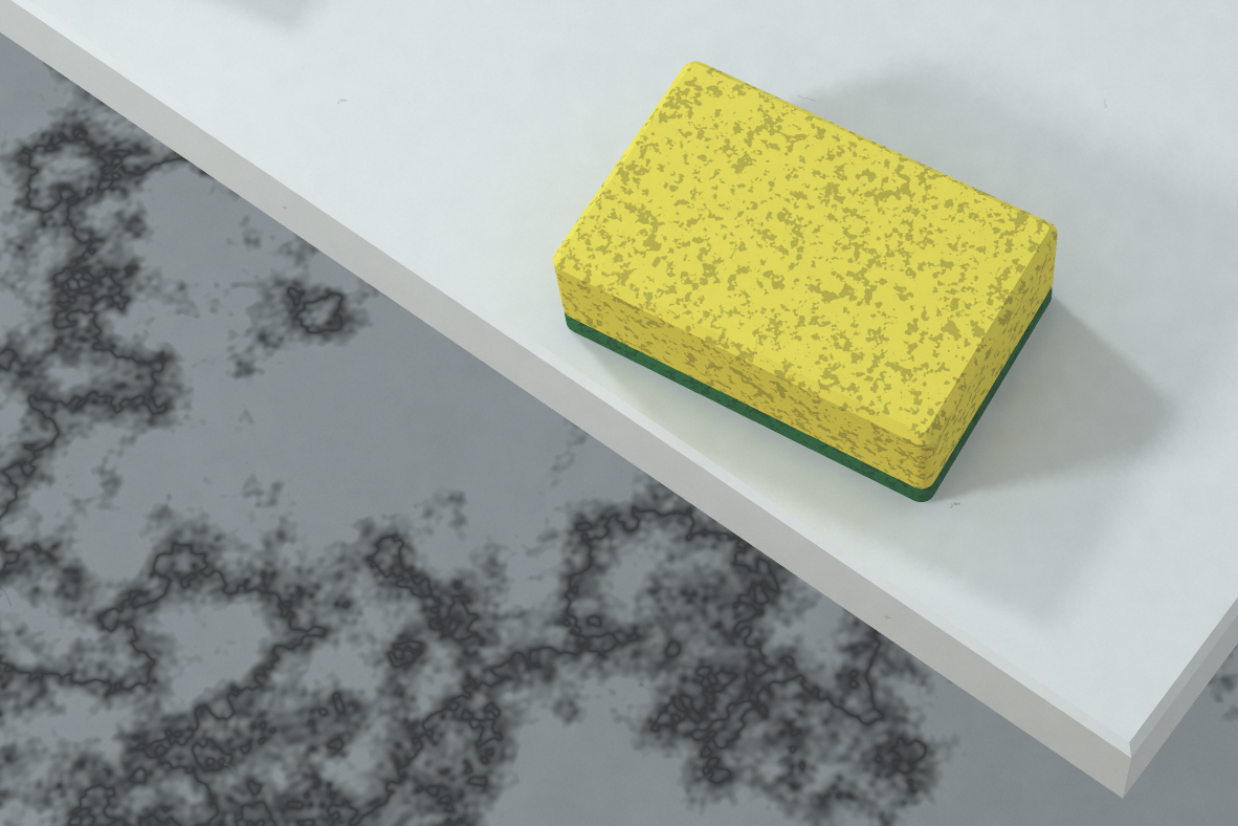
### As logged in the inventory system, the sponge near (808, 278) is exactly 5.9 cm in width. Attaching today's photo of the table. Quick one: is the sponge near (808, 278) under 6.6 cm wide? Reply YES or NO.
YES

